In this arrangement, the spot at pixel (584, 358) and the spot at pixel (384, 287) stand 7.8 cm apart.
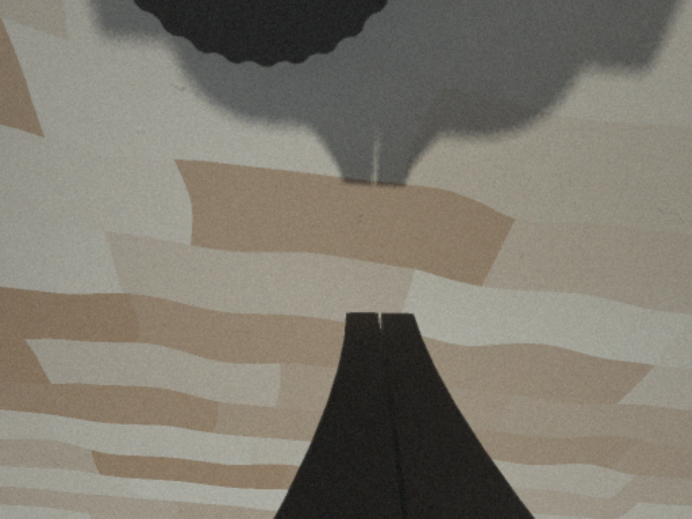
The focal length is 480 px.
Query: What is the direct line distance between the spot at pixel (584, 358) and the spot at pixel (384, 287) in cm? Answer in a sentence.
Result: I get 7.8 cm.
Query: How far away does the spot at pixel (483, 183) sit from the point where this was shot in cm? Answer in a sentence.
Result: The depth is 12.1 cm.
